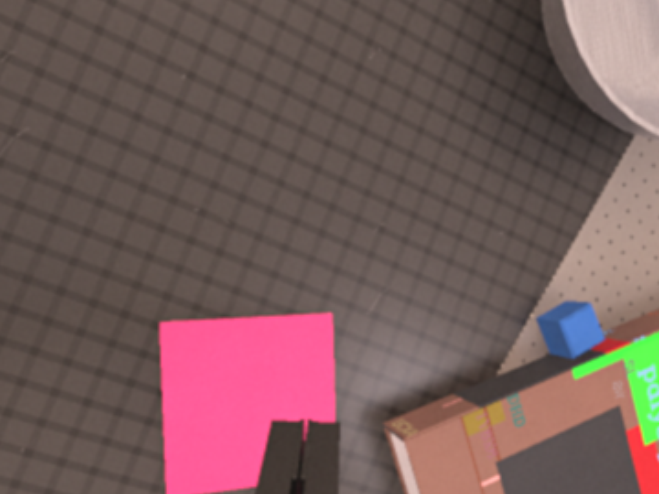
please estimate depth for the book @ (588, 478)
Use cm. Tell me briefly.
The depth at the book @ (588, 478) is 27.6cm.
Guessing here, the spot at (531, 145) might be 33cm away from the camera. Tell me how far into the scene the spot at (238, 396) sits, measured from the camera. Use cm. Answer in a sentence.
The distance from the camera to the spot at (238, 396) is 25.7cm.
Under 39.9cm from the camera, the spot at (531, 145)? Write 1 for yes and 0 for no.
1
